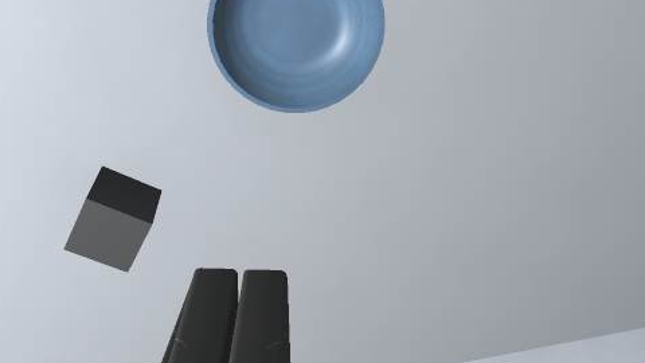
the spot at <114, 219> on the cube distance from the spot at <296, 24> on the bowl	15.8 cm
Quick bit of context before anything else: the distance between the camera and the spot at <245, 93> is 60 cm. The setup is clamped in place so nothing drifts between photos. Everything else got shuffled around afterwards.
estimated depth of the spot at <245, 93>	60 cm
